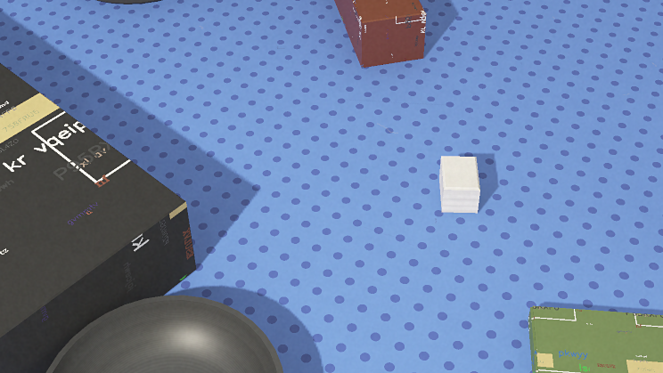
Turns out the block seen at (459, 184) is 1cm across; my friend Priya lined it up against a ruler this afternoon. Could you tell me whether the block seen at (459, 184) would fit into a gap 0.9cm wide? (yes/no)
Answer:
no
